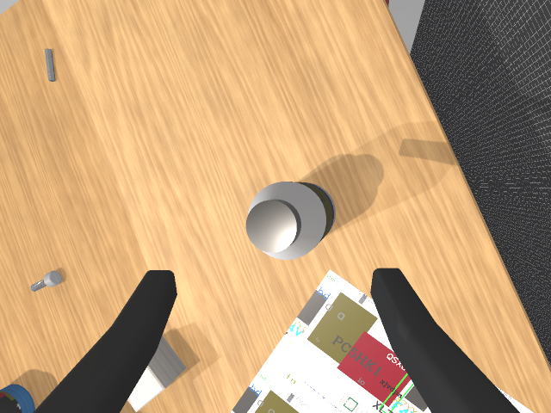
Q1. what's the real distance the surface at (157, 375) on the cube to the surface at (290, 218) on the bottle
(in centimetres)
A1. 21.2 cm

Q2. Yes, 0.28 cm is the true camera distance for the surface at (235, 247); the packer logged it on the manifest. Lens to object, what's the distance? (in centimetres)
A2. Roughly 32.8 cm. The 0.28 cm figure must have the wrong number or unit.

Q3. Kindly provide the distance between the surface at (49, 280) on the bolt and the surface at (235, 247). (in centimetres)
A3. 20 cm

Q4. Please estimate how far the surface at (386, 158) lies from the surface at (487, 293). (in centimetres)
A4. 12.9 cm

